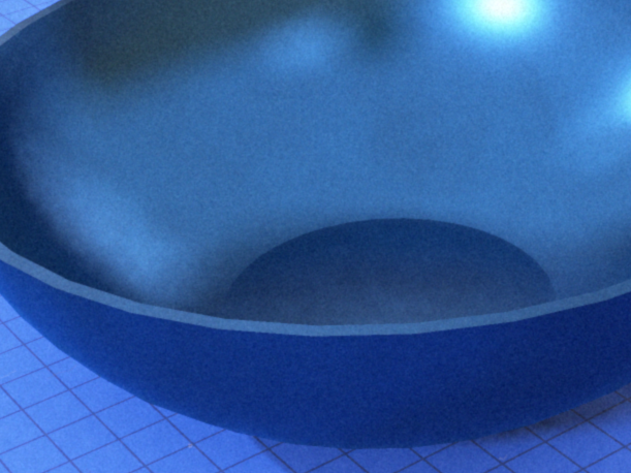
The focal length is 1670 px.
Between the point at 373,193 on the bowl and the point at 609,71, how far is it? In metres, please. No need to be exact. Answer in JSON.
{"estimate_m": 0.06}
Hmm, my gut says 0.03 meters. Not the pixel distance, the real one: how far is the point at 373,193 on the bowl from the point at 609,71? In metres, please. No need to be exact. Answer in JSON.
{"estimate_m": 0.06}
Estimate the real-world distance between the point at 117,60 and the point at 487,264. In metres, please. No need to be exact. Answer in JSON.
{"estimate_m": 0.1}
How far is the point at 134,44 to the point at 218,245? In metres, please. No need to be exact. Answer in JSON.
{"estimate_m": 0.05}
